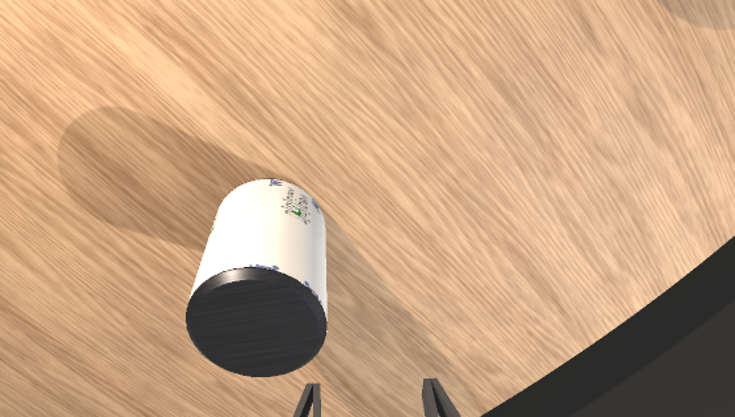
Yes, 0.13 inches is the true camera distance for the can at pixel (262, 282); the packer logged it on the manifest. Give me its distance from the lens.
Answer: It looks closer to 10.2 inches, so I'd double-check that 0.13 inches.
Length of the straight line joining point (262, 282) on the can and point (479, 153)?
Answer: Around 6.8 inches
